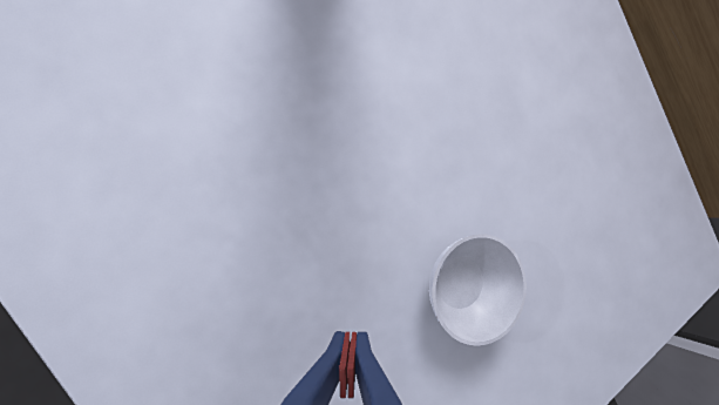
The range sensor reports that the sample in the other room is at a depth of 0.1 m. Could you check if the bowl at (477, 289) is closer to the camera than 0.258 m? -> No
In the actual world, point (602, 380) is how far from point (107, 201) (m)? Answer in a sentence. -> Going straight from point (602, 380) to point (107, 201) covers 0.499 m.
